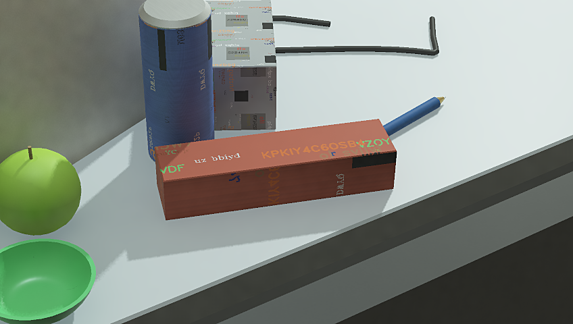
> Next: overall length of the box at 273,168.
about 18.1 cm
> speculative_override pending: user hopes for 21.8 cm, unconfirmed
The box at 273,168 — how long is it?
about 18.1 cm
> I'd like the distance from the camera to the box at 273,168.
about 81.8 cm
